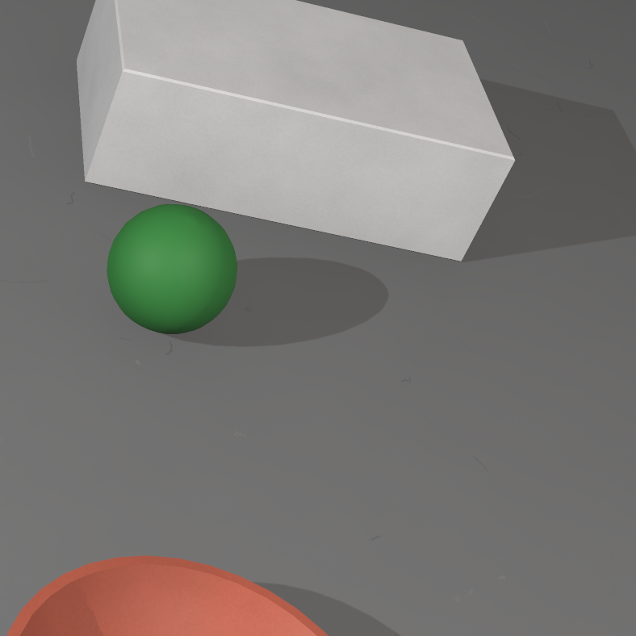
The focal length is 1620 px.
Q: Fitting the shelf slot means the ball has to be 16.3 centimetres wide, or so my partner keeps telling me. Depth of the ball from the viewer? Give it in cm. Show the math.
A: True size: about 4.2 cm
Endpoints: (107, 269), (236, 269)
Apparent size = 236 - 107 = 129 px
Depth = focal length * true size / apparent size = 1620 * 4.2 / 129 = 52.7 cm
